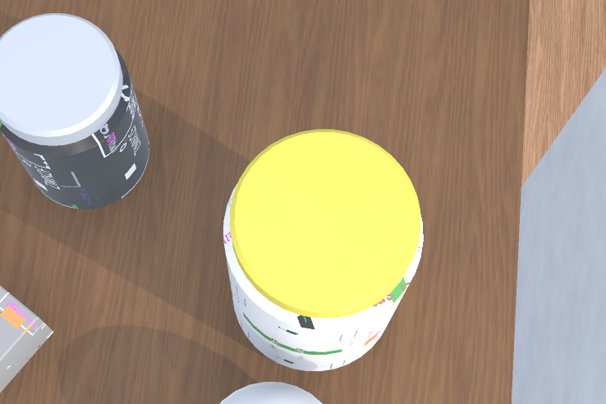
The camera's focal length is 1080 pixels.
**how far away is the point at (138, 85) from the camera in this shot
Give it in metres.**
Approximately 0.59 m.

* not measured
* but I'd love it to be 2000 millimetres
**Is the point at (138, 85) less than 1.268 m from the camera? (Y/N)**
Y.

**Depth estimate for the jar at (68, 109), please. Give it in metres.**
Approximately 0.47 m.

